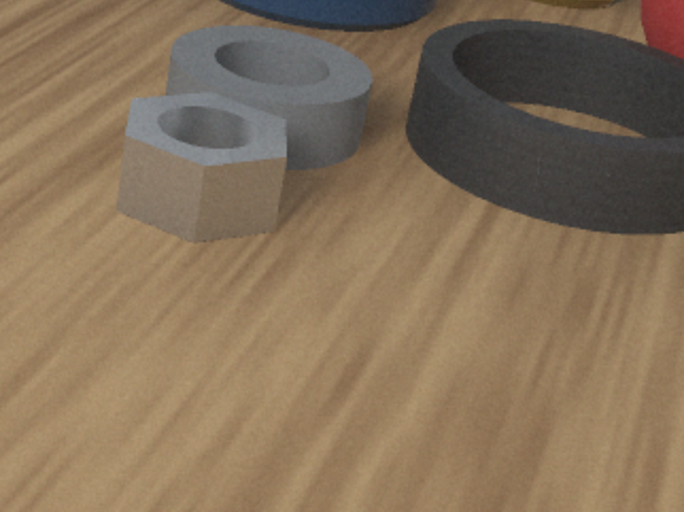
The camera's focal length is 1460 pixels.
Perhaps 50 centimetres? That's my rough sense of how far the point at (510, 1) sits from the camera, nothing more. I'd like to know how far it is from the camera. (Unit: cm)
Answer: 55.1 centimetres
